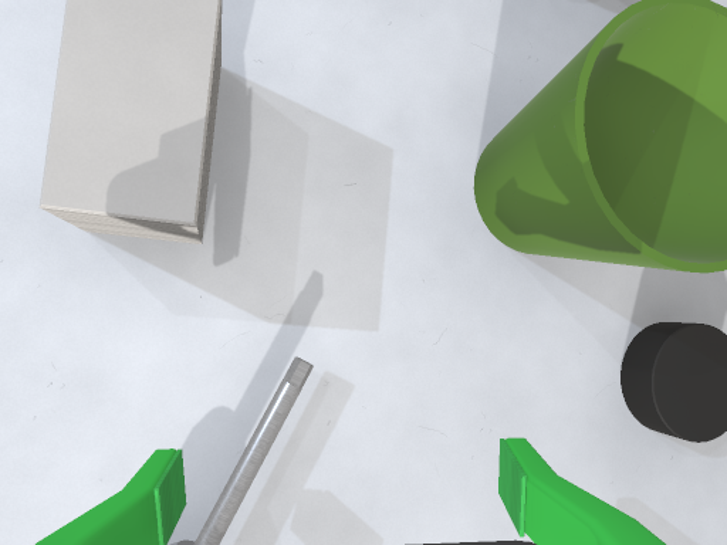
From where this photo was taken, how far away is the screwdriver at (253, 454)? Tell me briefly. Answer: Roughly 19.7 cm from the viewpoint.
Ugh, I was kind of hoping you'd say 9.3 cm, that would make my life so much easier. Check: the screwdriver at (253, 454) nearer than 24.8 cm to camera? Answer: Yes
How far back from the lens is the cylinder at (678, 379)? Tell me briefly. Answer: Roughly 24.4 cm.
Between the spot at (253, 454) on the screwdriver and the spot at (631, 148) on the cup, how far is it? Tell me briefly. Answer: They're about 20 cm apart.
